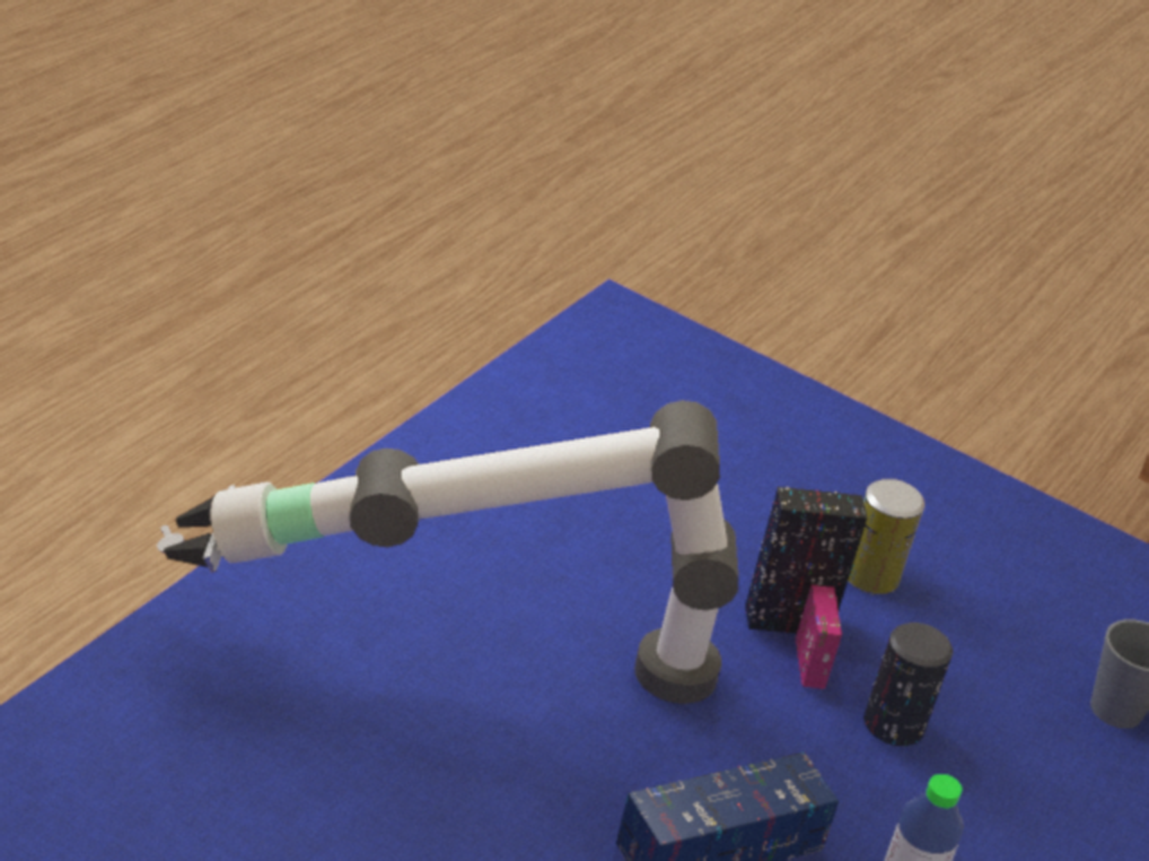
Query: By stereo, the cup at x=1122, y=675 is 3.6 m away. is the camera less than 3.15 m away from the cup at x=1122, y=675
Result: no
